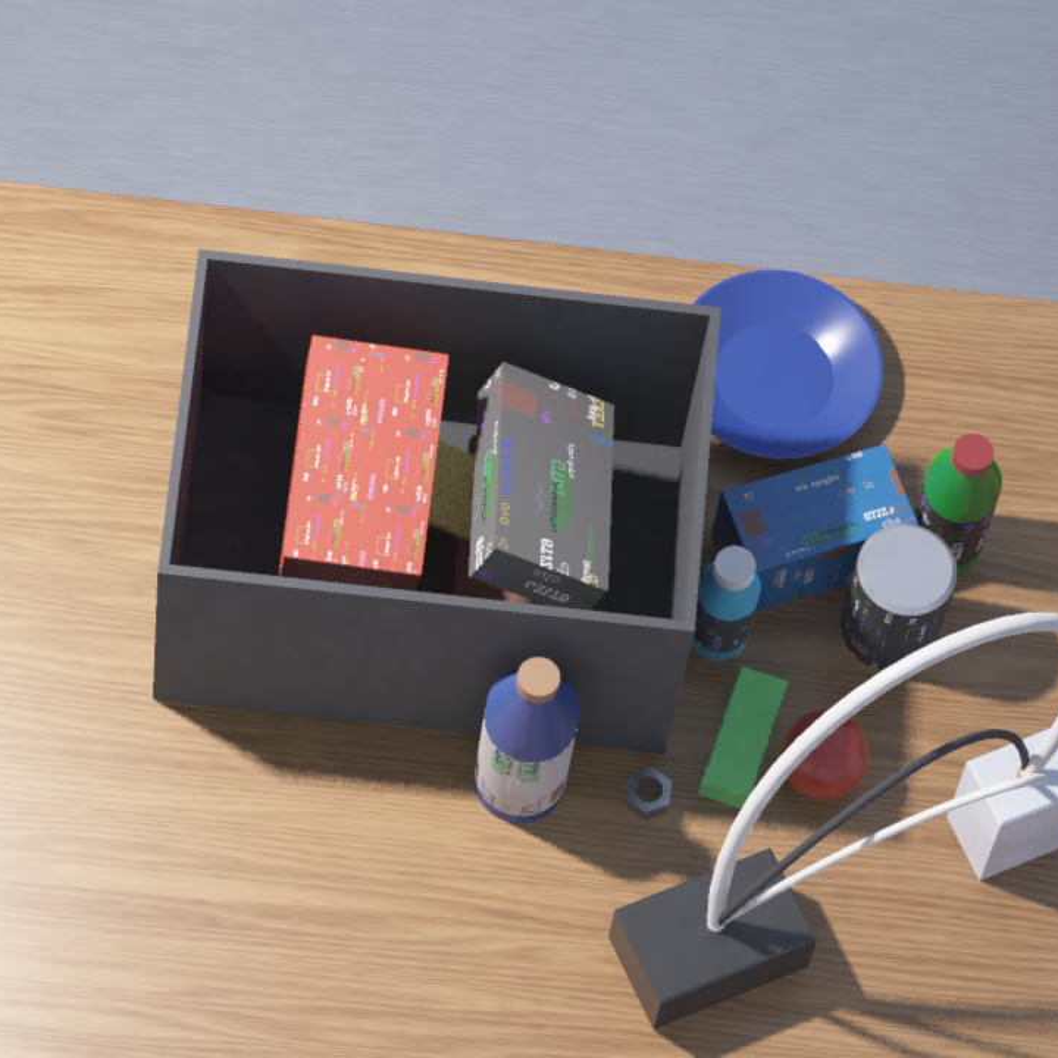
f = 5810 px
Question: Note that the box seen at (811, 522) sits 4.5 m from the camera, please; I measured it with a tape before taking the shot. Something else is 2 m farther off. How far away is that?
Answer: 6.5 m

